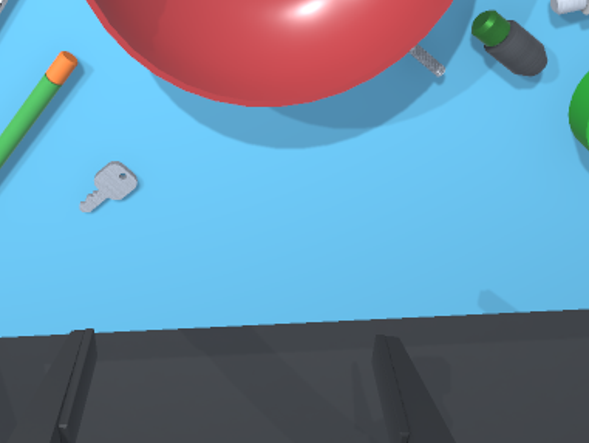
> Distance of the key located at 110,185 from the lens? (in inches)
About 13.6 inches
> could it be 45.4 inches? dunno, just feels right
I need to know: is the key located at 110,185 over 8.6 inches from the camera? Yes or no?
Yes
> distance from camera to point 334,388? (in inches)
About 66.3 inches
